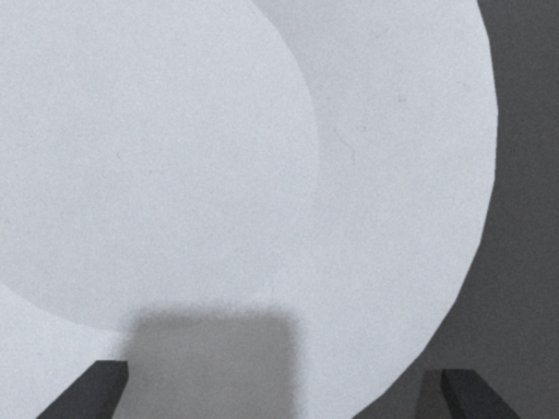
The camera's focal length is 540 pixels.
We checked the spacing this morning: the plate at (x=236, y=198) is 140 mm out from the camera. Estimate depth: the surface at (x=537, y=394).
161 mm
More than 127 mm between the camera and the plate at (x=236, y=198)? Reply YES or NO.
YES
